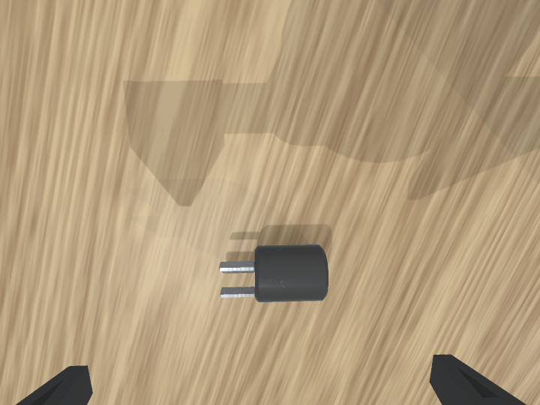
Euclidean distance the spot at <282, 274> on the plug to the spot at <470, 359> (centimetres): 13
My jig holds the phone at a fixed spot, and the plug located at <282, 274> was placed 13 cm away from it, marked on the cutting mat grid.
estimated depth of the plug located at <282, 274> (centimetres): 13
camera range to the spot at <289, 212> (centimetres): 14.8
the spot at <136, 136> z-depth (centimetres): 13.6
